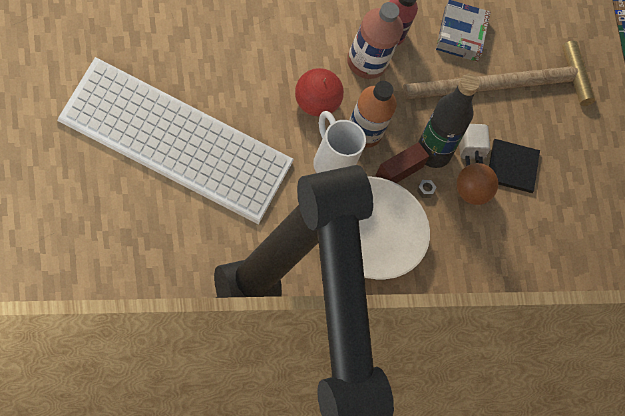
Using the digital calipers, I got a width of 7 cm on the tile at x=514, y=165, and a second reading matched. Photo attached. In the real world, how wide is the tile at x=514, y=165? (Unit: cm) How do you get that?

True size = 7.0 cm (your figure)
Answer: 7.0 cm
